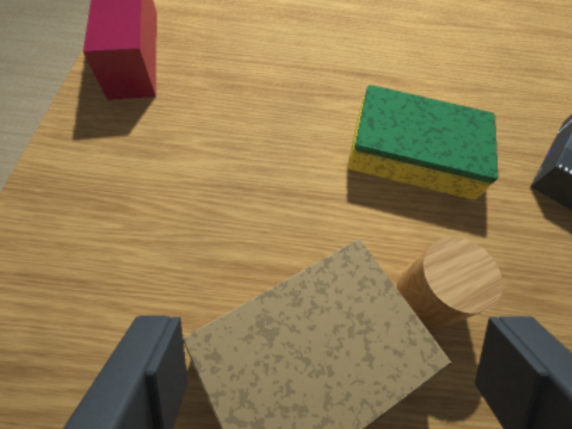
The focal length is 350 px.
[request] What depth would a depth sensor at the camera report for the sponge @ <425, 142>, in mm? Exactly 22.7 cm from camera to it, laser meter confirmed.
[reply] According to the information above, 227 millimetres.
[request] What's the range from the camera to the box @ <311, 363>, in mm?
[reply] Depth: 155 millimetres.
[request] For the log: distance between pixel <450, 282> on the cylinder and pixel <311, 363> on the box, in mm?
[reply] 77 millimetres
